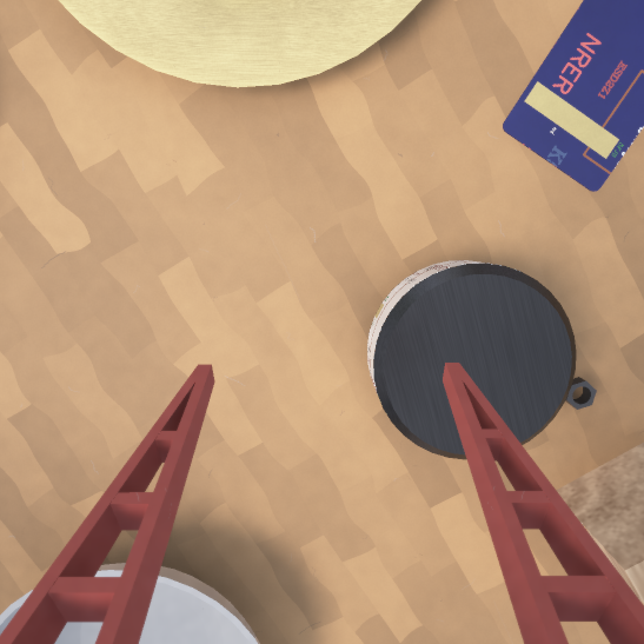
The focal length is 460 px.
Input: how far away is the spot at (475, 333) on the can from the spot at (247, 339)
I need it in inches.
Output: 4.1 inches.
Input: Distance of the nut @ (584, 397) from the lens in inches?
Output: 8.9 inches.
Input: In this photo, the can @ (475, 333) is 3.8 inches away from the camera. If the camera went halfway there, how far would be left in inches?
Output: 1.9 inches.
